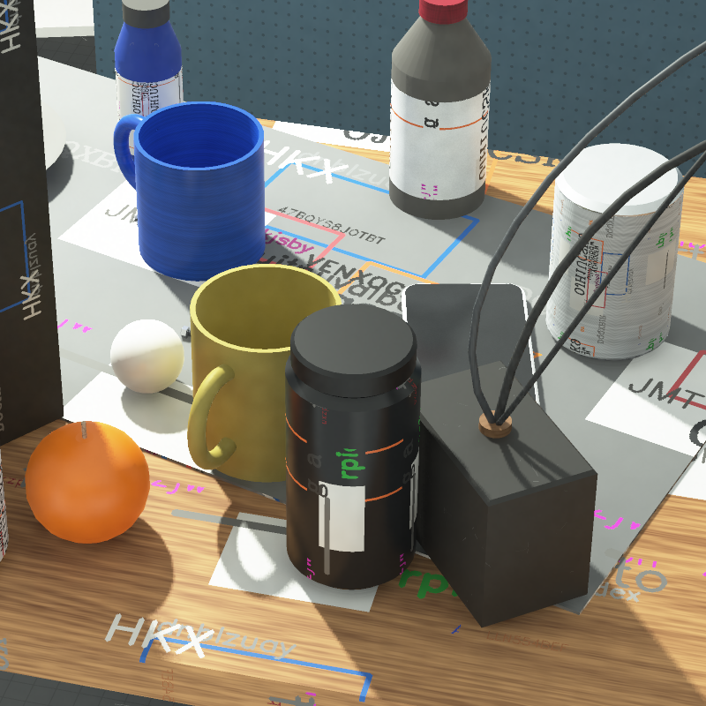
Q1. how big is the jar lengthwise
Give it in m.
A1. 0.15 m

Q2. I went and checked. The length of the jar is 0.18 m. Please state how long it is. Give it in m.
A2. 0.18 m

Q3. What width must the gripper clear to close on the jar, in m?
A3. 0.08 m

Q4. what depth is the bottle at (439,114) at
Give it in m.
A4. 1.88 m

